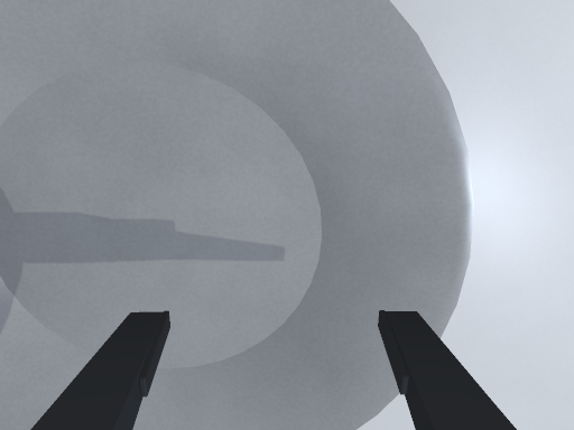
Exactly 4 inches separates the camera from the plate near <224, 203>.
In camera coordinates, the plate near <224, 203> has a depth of 4 inches.
